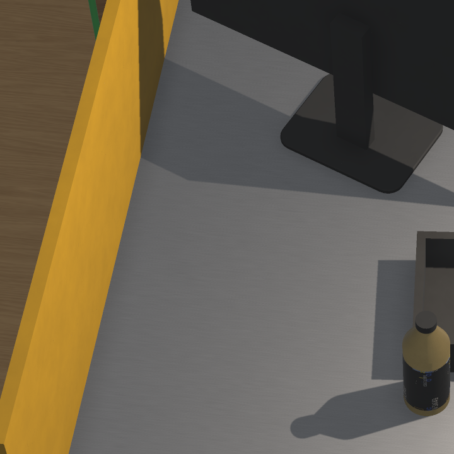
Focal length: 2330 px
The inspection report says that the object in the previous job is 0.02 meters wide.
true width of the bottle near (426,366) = 0.07 meters
